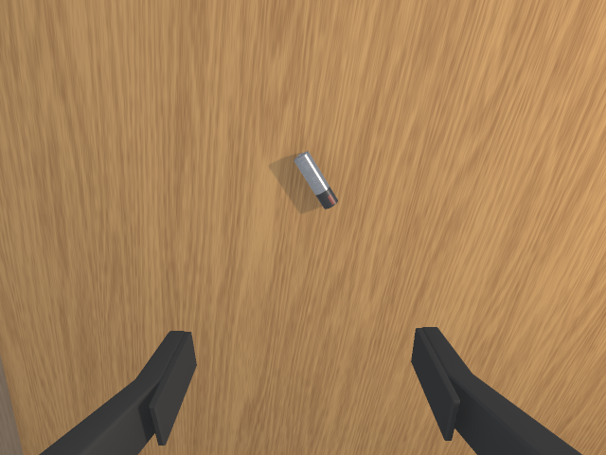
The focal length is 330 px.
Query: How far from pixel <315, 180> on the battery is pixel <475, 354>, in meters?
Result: 0.268 metres.
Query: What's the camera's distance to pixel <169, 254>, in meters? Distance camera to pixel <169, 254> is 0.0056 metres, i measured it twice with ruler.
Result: It looks closer to 0.306 metres, so I'd double-check that 0.0056 metres.
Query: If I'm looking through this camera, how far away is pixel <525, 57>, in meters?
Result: 0.255 metres.
